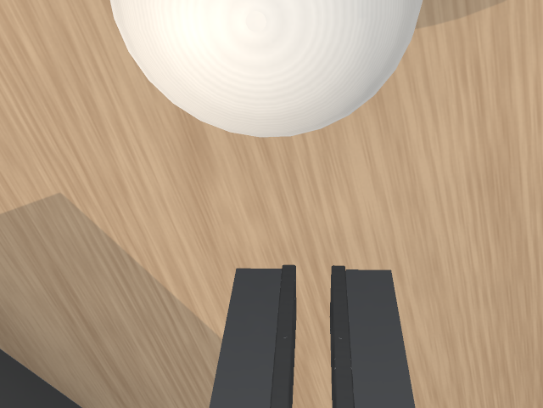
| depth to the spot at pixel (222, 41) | 3 inches |
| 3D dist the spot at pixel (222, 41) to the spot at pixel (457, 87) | 2.8 inches |
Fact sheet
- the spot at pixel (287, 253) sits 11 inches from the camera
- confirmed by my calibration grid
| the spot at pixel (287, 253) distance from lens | 11 inches |
